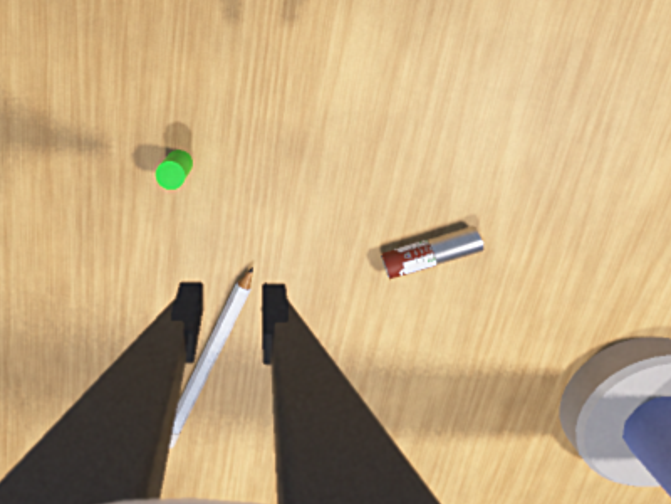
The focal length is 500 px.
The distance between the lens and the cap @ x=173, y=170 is 22.5 centimeters.
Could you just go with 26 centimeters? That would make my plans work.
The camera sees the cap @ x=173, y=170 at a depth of 22.5 centimeters.
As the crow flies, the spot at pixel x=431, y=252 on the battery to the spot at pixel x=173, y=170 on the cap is 13.8 centimeters.
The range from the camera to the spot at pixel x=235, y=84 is 23.7 centimeters.
